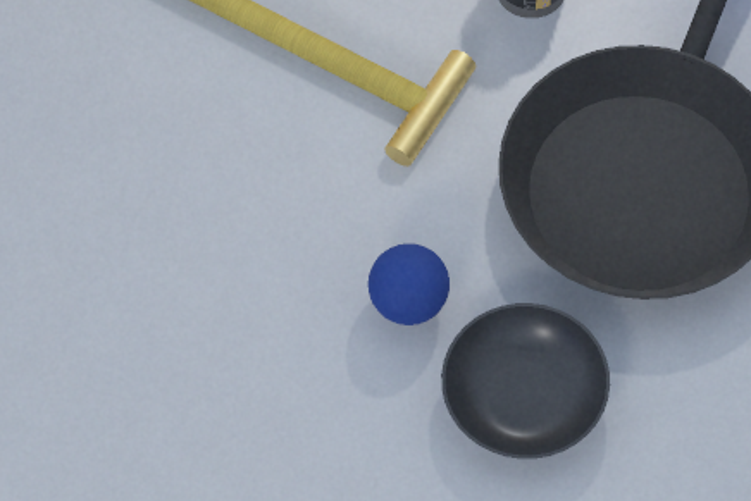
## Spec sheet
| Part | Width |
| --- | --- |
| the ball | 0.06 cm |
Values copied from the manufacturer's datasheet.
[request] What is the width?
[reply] Roughly 0.06m. The 0.06 cm figure must have the wrong number or unit.
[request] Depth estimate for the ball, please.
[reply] 1.83m
